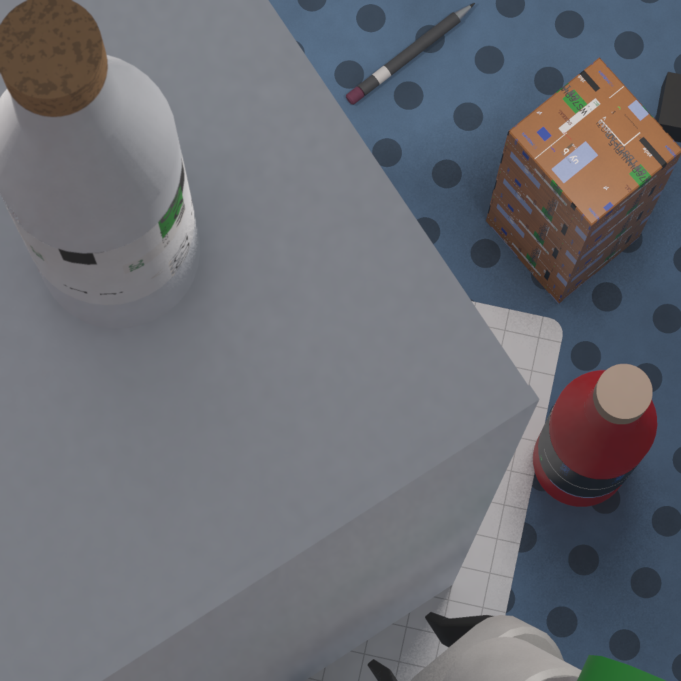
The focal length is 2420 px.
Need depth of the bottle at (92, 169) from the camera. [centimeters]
The range from the camera to the bottle at (92, 169) is 72.6 cm.
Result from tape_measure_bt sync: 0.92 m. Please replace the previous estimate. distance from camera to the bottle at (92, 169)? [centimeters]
Relative to the camera, the bottle at (92, 169) sits at a depth of 92 cm.
